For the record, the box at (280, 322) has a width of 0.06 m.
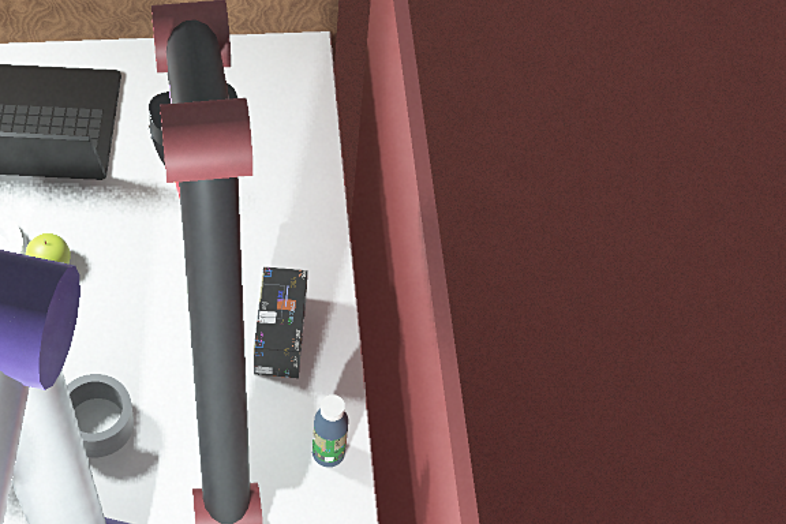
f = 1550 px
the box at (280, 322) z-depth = 1.95 m
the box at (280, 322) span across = 0.06 m
